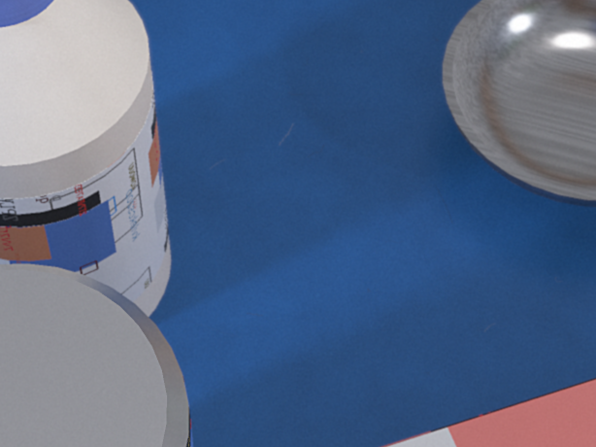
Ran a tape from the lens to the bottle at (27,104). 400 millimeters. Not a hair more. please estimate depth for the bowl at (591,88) roughly 560 millimeters
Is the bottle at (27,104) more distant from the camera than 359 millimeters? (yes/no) yes
